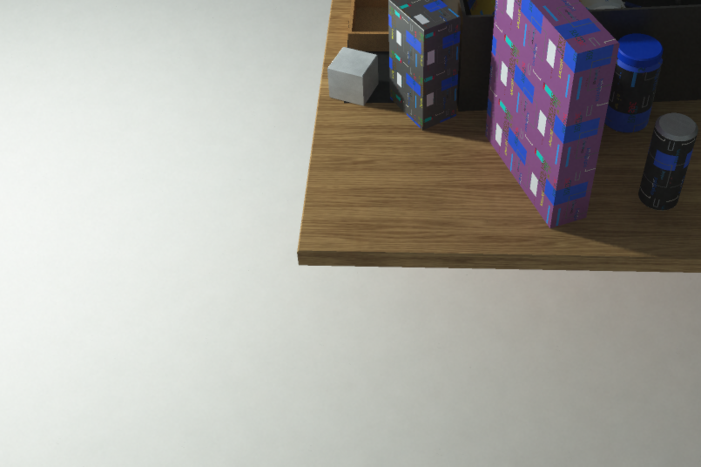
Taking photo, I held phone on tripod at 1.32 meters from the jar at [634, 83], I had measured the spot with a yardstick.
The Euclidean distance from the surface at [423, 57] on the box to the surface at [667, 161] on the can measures 0.35 meters.
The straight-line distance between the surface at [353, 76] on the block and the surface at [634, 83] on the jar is 0.41 meters.
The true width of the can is 0.05 meters.
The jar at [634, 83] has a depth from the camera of 1.32 meters.
